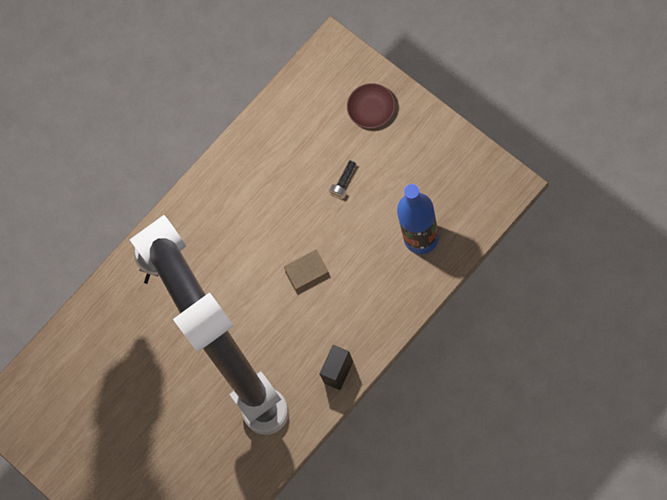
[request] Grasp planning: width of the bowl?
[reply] around 0.1 metres
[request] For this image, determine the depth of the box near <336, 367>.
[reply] around 3.62 metres
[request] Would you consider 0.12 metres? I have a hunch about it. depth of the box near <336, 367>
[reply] around 3.62 metres
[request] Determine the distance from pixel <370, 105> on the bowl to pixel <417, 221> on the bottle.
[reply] around 0.41 metres
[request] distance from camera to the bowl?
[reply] around 3.88 metres
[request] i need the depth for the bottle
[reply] around 3.58 metres
